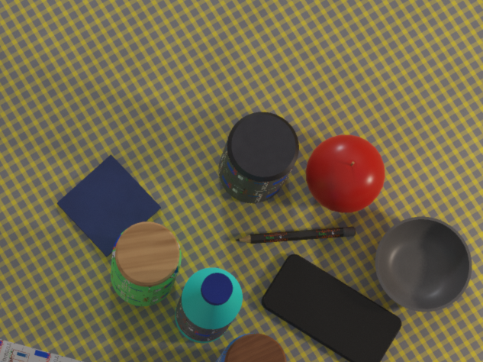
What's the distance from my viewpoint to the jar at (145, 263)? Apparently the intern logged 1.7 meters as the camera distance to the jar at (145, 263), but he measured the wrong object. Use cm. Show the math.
Real size ≈ 6.8 cm
Edges: (112, 253), (177, 274)
Apparent size = √((177 - 112)² + (274 - 253)²) = 68 px
Focal length ≈ 1530 px
Distance from the camera = focal length · real size / apparent size = 1530 · 6.8 / 68 = 153.0 cm
